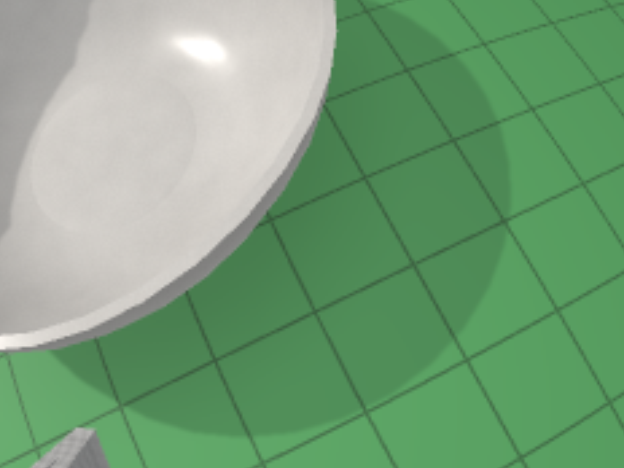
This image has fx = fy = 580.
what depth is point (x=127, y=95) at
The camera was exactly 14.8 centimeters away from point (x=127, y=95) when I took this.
14.8 centimeters
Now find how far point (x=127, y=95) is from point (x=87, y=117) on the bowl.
1.2 centimeters
